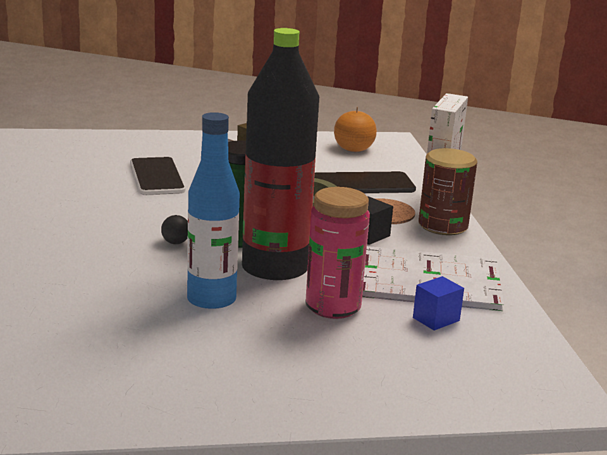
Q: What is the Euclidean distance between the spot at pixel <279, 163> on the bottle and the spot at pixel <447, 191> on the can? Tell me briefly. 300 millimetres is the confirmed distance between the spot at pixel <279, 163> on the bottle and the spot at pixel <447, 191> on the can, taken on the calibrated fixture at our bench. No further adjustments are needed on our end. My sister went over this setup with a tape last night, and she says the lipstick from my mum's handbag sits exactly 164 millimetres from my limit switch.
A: 300 millimetres
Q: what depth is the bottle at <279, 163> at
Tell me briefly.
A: The depth is 1177 millimetres.
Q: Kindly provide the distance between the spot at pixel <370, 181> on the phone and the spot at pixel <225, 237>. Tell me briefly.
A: I get 475 millimetres.
